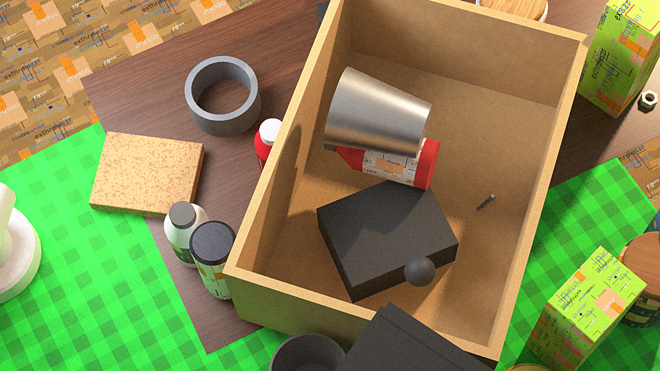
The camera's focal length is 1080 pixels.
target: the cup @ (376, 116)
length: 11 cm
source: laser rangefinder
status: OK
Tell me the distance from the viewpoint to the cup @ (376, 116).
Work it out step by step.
Physical size ~ 11.0 cm (given)
Endpoints: (331, 103), (424, 134)
Size in pixels = sqrt((424 - 331)**2 + (134 - 103)**2) = 98 px
Distance from the camera = focal length * physical size / size in pixels = 1080 * 11.0 / 98 = 121.2 cm
